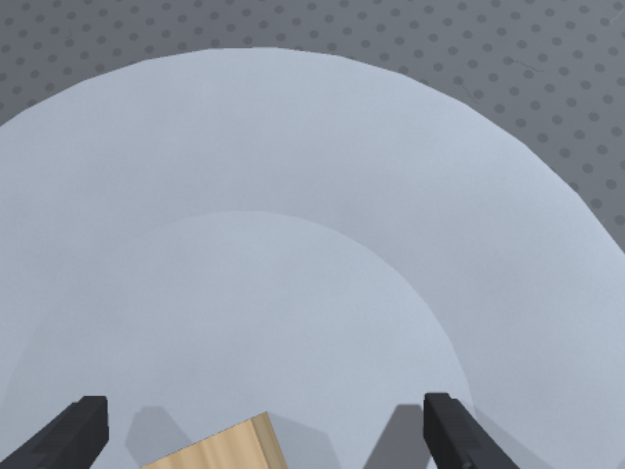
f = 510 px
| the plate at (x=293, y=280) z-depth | 0.172 meters. |
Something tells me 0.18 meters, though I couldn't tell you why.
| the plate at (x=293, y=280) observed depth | 0.172 meters. |
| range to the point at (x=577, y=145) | 0.184 meters. |
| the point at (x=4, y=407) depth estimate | 0.164 meters. |
